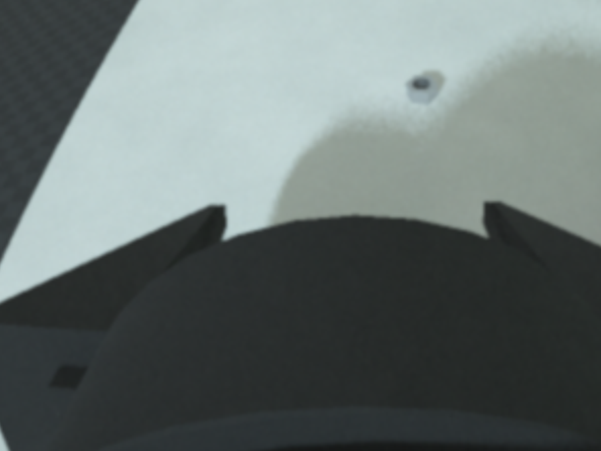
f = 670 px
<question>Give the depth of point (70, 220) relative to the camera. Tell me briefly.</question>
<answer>It's about 213 mm away.</answer>
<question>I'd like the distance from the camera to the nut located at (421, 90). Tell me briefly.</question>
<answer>The camera is 217 mm from the nut located at (421, 90).</answer>
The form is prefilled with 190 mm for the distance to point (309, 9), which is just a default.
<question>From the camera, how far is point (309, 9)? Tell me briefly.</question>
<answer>Maybe 271 mm.</answer>
